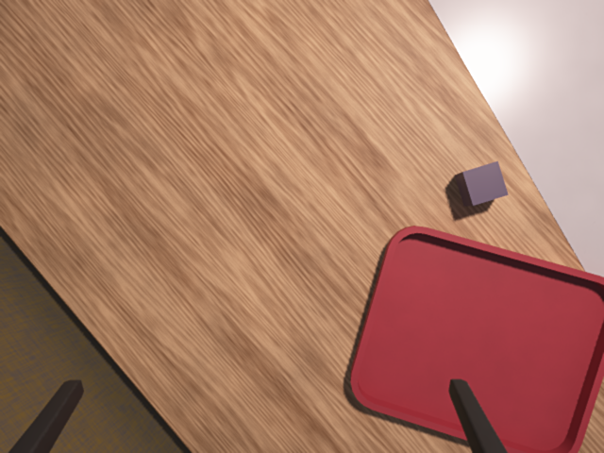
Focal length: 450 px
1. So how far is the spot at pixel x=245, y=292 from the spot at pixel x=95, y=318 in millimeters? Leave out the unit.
131
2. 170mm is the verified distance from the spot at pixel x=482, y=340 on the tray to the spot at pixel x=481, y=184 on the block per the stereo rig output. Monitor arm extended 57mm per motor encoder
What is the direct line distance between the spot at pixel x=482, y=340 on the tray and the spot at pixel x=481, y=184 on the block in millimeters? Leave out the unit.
170
